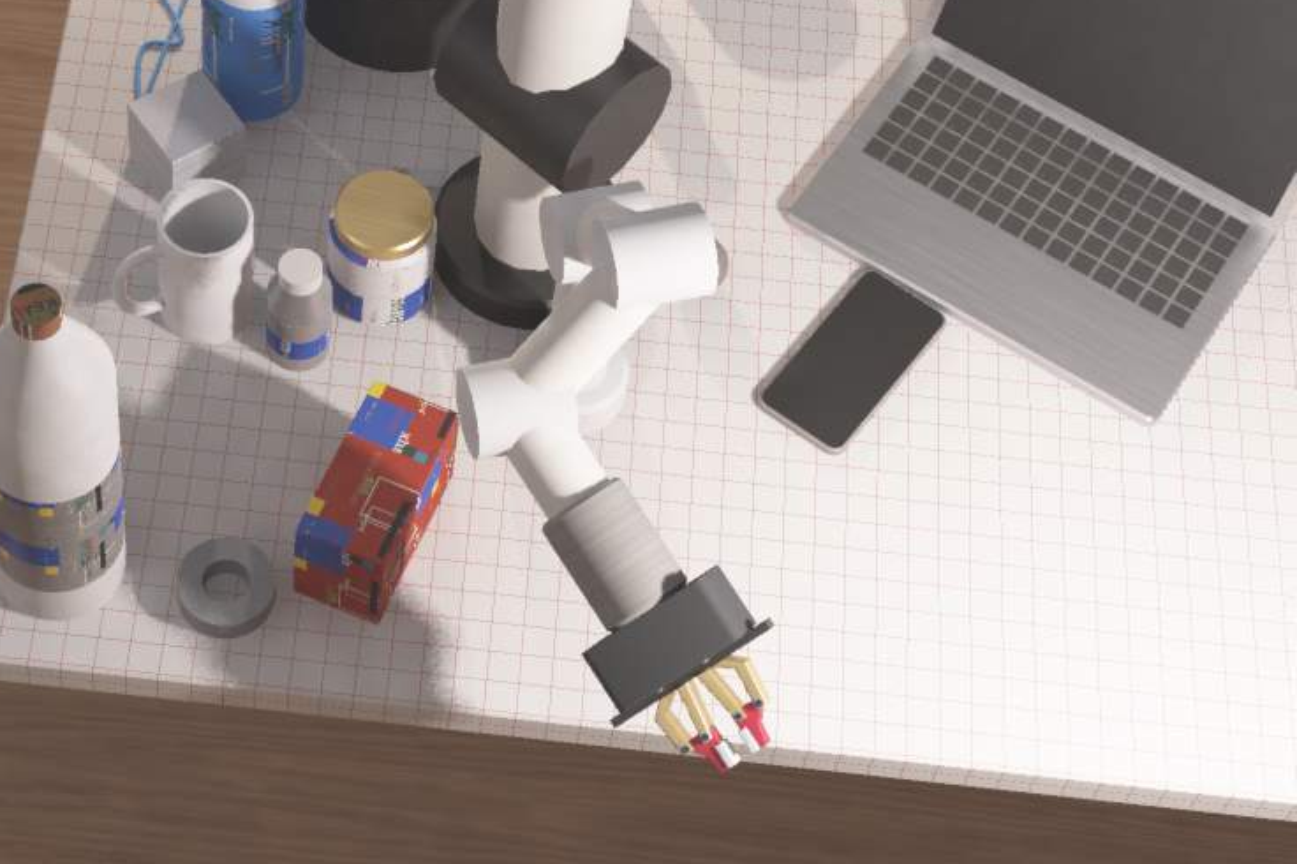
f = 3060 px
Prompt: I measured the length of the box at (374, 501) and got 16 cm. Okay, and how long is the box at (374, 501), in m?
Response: 0.16

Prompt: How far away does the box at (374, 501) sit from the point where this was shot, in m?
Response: 2.16

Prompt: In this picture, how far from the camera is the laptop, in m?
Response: 2.48

